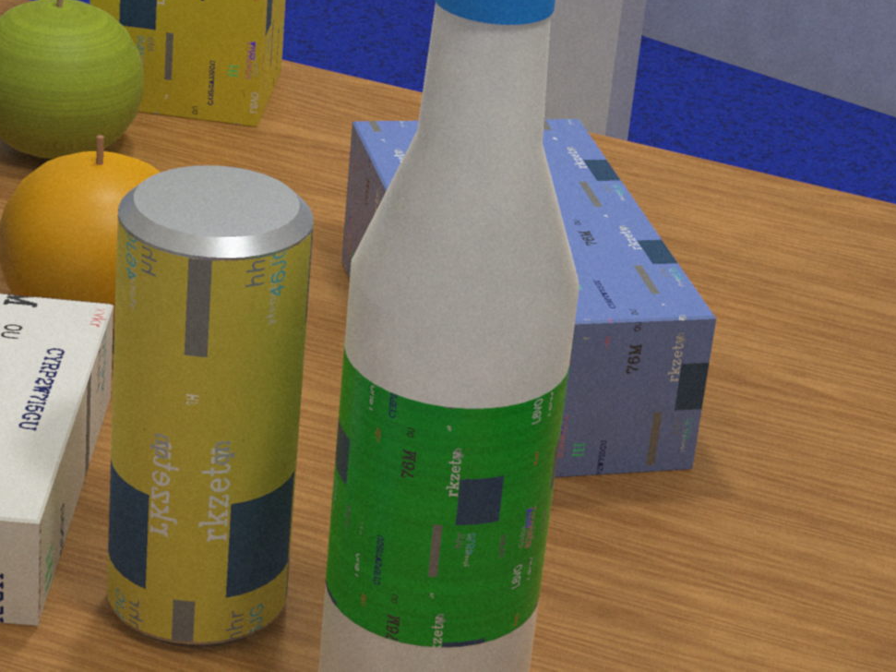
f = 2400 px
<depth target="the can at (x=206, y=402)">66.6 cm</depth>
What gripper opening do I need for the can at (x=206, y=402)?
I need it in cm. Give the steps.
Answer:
Distance from the camera = 66.6 cm (from the question)
Edges: (113, 403), (300, 409)
Size in the image = √((300 - 113)² + (409 - 403)²) = 187 px
Real size = distance from the camera · size in the image / focal length = 66.6 · 187 / 2400 = 5.2 cm
